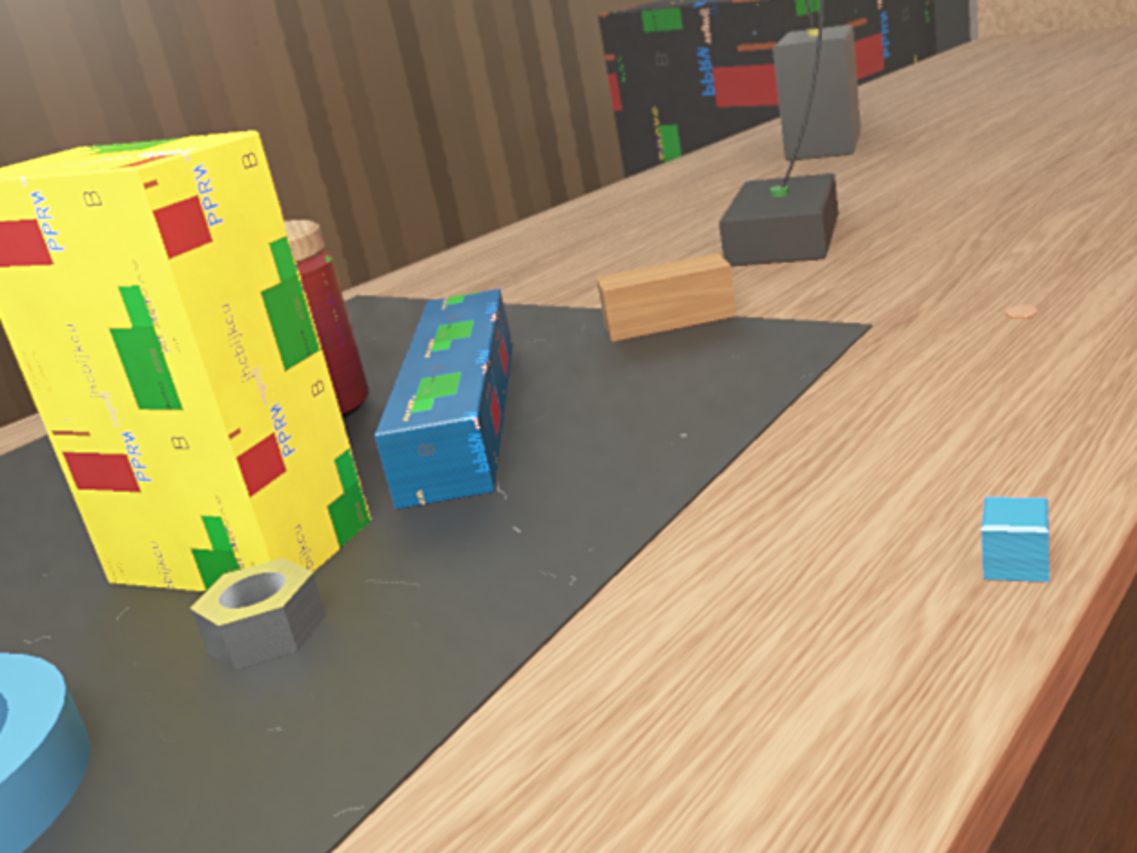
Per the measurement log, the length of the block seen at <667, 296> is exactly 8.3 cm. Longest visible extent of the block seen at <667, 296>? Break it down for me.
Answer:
Real span ≈ 8.3 cm (as stated)
There's nothing to calculate: the length is 8.3 cm.
